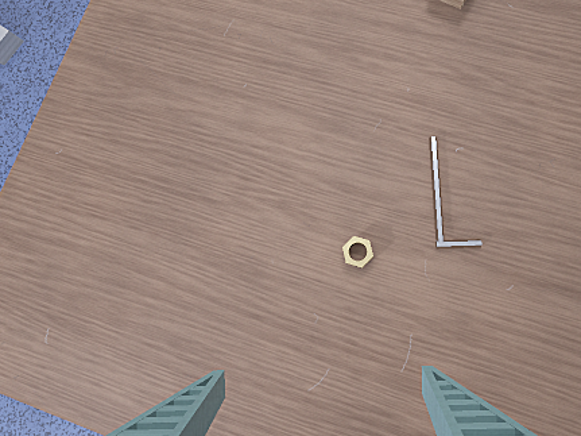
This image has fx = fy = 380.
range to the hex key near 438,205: 25 cm
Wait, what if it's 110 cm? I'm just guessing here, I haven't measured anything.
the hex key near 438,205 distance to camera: 25 cm
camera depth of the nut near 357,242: 26 cm
